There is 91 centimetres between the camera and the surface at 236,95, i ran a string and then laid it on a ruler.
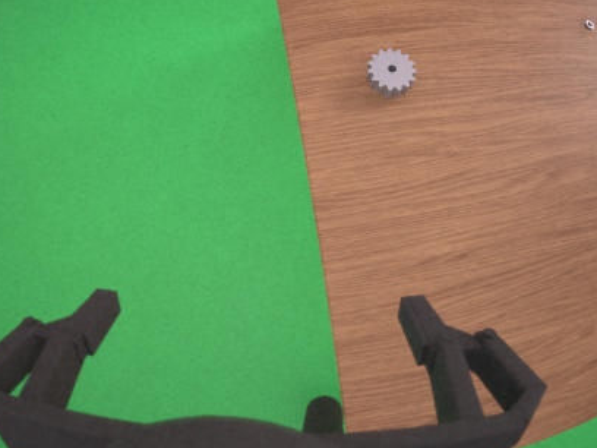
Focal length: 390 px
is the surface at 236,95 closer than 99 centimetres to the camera yes
